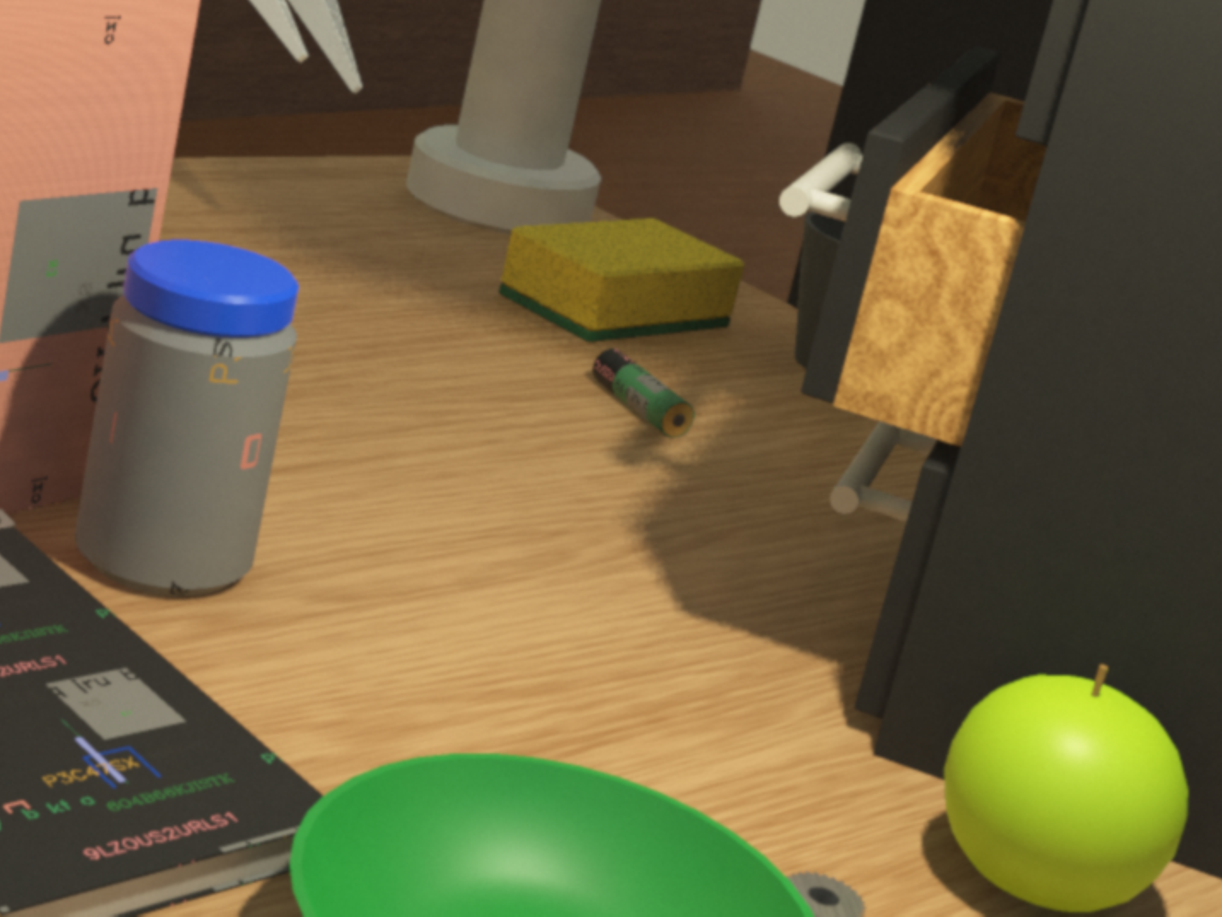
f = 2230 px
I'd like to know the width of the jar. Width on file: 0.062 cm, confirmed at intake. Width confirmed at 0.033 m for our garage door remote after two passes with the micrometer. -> 0.062 cm can't be right. It looks like about 0.062 m.
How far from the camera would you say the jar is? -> approx. 0.751 m
